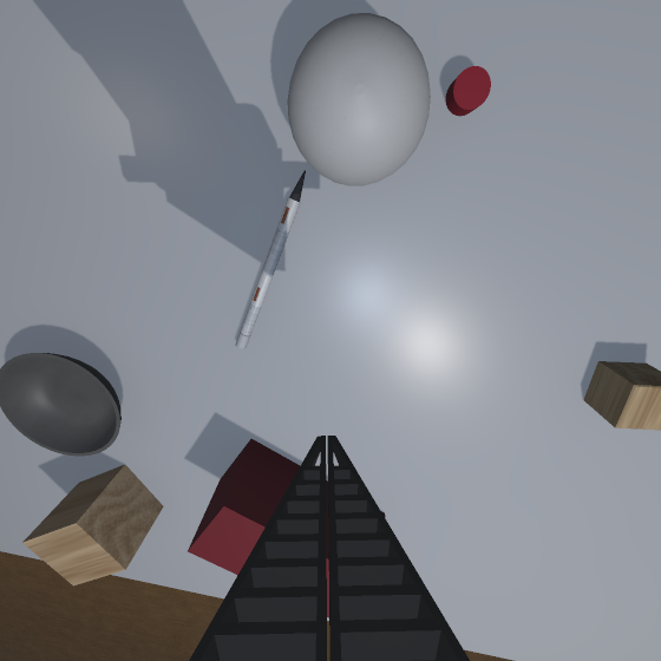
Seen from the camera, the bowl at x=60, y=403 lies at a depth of 270 millimeters.
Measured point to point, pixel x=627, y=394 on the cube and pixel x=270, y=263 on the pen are 244 millimeters apart.
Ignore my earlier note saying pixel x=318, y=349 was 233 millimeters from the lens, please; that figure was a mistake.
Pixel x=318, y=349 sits 243 millimeters from the camera.
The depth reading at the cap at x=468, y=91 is 166 millimeters.
